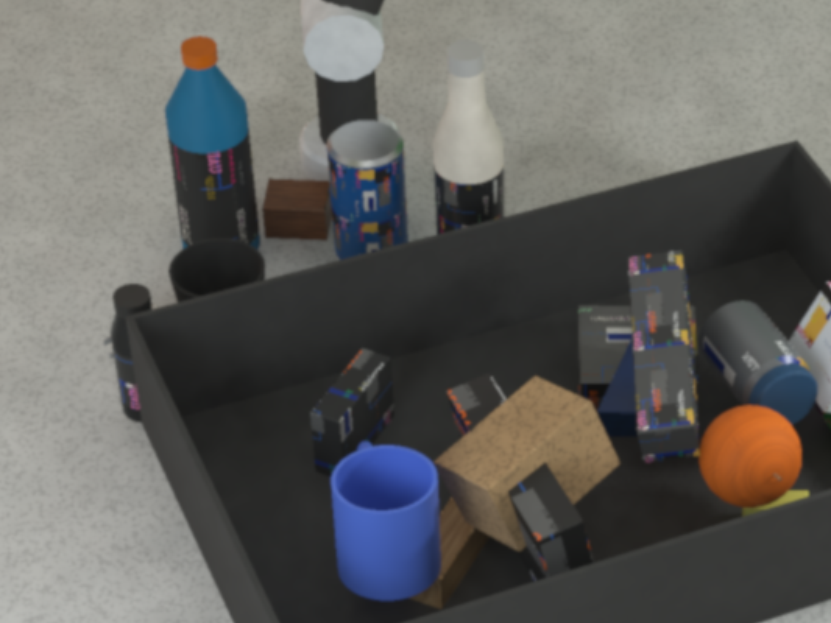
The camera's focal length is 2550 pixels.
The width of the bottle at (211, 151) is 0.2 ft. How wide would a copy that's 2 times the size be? That comes to 0.4 ft.
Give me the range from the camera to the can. The z-distance from the camera to the can is 6.5 ft.
